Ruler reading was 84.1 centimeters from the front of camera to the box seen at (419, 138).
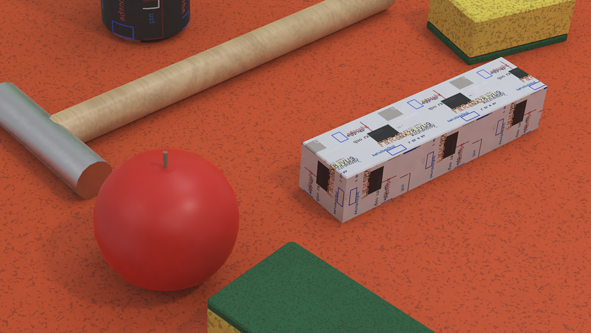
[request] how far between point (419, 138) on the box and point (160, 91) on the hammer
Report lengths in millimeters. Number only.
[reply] 211
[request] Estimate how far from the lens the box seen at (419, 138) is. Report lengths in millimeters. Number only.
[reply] 841
